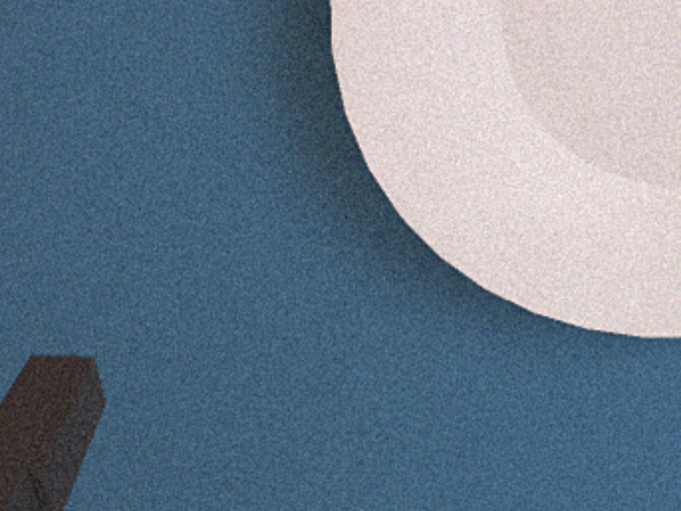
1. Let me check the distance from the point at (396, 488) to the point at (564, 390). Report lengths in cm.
7.4 centimeters
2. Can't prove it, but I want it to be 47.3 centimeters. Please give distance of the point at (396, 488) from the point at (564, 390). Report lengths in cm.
7.4 centimeters
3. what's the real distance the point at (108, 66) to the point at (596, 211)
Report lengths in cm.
14 centimeters
